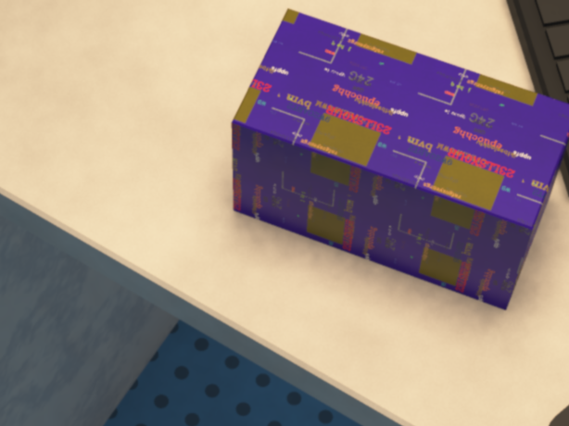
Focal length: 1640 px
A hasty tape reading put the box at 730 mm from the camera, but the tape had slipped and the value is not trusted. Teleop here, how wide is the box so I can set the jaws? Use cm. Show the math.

Distance from the camera ~ 67.2 cm
Edges: (243, 99), (544, 209)
Size in the image = sqrt((544 - 243)**2 + (209 - 99)**2) = 320 px
True size = distance from the camera * size in the image / focal length = 67.2 * 320 / 1640 = 13.1 cm
